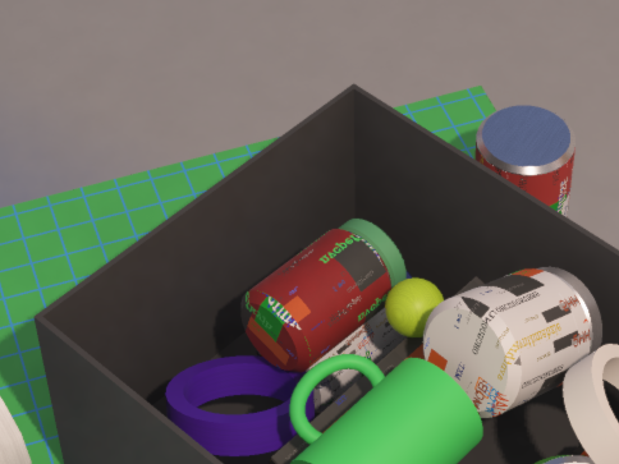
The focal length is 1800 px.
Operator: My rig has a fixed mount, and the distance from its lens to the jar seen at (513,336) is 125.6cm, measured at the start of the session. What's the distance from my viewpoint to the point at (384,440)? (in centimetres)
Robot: about 124.2cm
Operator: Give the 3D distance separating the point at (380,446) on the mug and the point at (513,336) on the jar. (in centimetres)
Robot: about 12cm
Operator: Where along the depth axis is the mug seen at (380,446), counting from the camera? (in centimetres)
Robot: about 123.9cm
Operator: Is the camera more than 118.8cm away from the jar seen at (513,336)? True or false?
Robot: true
